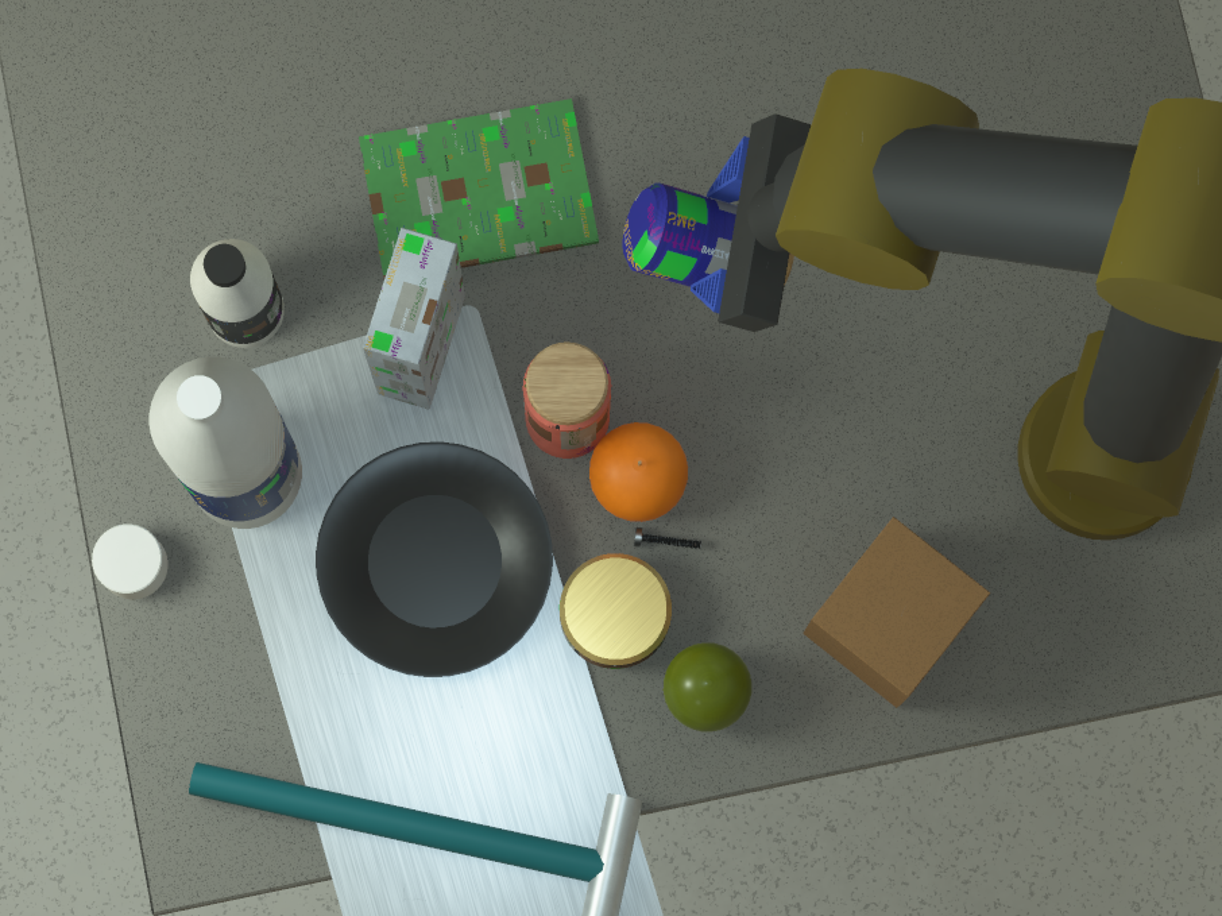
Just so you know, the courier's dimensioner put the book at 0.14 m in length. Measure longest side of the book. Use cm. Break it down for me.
Physical size = 14.0 cm, as given
Answer: 14.0 cm
